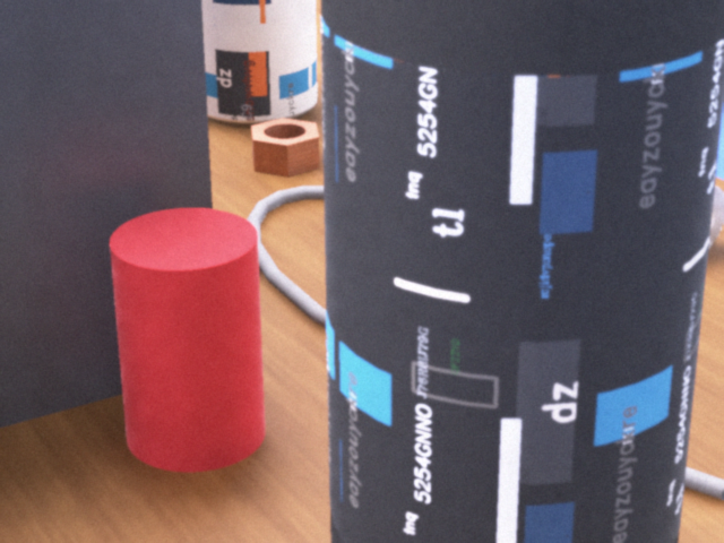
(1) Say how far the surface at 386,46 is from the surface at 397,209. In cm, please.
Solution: The distance is about 3 cm.
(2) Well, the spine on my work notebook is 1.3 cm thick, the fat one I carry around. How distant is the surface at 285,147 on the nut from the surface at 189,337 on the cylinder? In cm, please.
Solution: Roughly 20.7 cm in a straight line.
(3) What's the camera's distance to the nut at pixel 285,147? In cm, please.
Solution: Looks like 60.1 cm.
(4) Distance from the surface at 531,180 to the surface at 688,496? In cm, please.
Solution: 17.3 cm
